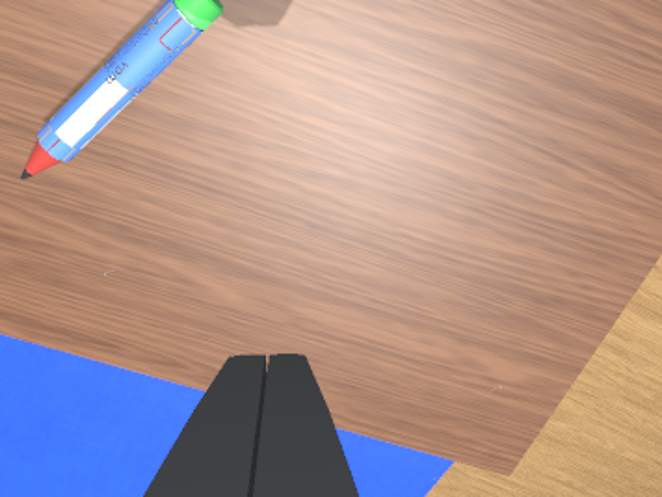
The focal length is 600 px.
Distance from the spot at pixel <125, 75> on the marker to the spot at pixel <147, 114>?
It comes to 2.7 cm.
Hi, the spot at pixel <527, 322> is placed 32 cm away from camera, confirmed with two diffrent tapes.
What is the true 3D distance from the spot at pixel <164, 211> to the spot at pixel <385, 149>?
It comes to 11 cm.
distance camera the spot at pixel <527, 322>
That's given as 32 cm.
